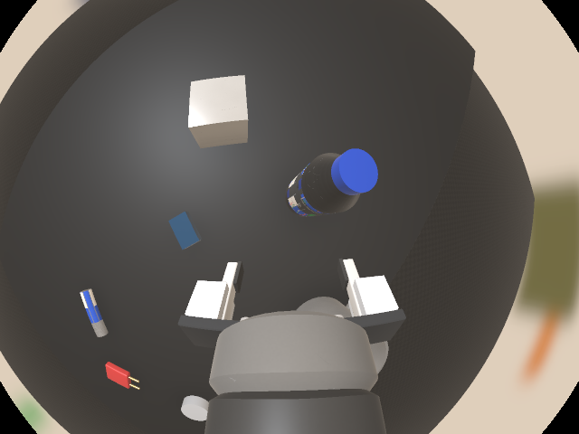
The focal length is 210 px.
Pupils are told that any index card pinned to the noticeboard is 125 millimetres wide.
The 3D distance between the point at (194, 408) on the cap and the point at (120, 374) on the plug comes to 129 millimetres.
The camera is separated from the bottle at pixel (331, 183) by 142 millimetres.
